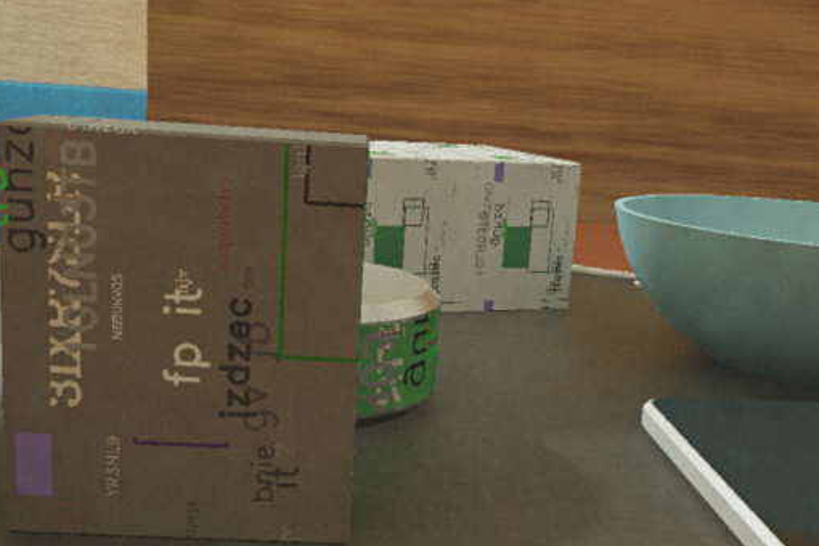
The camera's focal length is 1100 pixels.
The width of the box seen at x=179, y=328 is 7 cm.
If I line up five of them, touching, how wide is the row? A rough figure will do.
35 cm

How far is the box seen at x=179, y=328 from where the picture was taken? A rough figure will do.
22 cm

